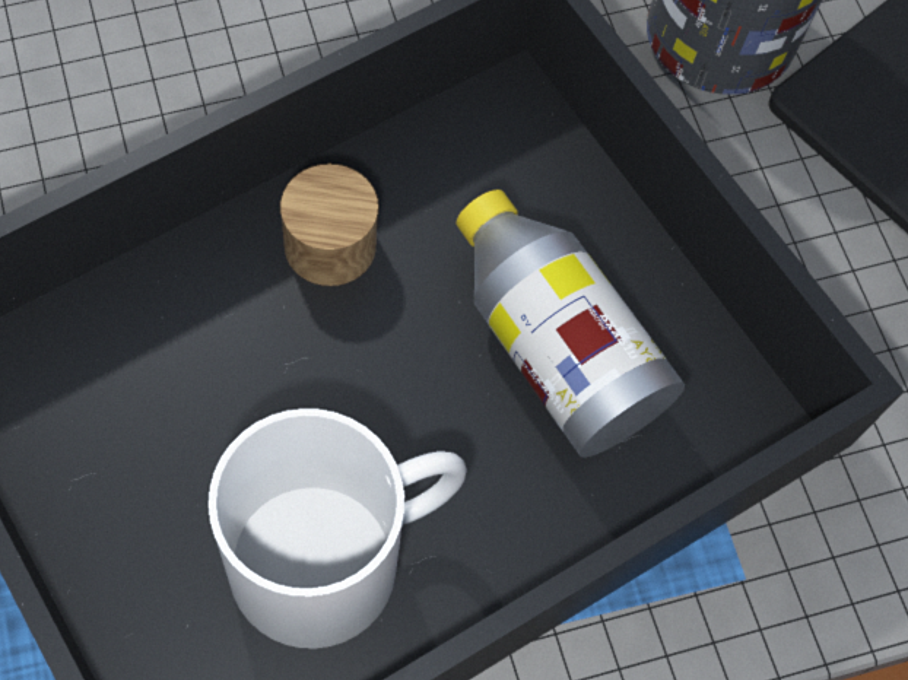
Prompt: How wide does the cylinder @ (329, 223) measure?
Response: 4.8 centimetres.

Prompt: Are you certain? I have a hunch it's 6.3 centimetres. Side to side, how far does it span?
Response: 4.8 centimetres.

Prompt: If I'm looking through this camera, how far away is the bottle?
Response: 68.3 centimetres.

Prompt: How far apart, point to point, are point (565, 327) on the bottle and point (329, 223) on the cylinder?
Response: 13.5 centimetres.

